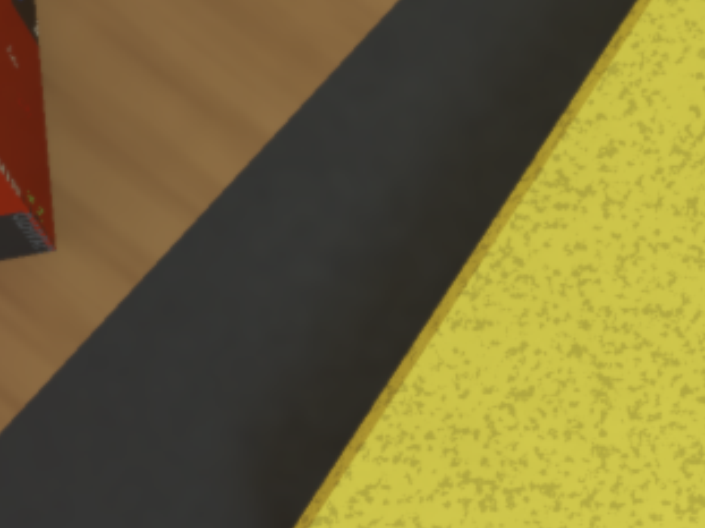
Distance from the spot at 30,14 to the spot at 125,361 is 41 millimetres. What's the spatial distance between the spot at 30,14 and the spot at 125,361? I get 41 millimetres.
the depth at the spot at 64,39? Depth: 398 millimetres.
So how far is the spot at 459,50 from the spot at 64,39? It comes to 43 millimetres.
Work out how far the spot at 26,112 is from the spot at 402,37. It comes to 40 millimetres.
